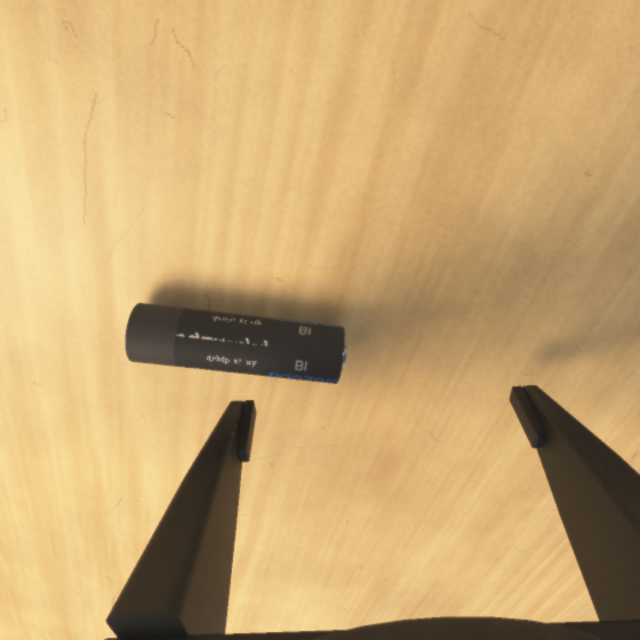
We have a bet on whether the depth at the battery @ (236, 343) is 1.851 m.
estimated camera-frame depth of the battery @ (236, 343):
0.104 m
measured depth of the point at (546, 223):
0.1 m
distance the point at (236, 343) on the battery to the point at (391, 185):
0.049 m
